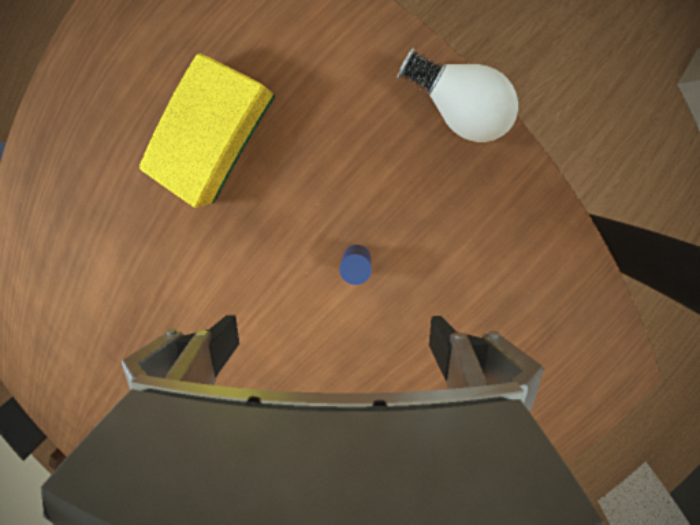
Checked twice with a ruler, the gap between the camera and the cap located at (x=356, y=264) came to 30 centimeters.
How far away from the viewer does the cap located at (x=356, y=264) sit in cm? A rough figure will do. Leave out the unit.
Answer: 30
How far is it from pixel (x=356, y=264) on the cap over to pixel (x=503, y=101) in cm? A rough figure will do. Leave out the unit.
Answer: 20
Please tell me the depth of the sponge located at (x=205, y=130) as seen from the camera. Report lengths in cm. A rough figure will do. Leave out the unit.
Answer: 27
